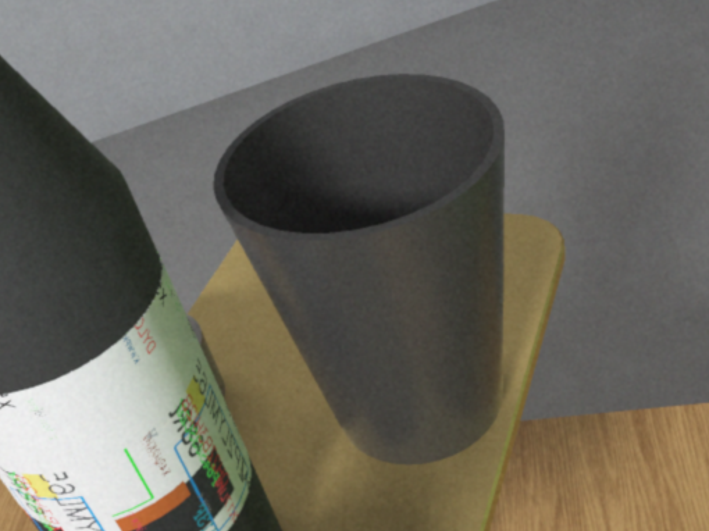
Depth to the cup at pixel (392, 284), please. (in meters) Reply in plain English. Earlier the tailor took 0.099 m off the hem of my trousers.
Relative to the camera, the cup at pixel (392, 284) sits at a depth of 0.247 m.
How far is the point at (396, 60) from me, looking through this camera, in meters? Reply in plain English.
Along the camera's viewing axis, the point at (396, 60) is 2.735 m out.
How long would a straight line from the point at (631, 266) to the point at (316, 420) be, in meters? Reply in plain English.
The vector from the point at (631, 266) to the point at (316, 420) has a length of 1.597 m.
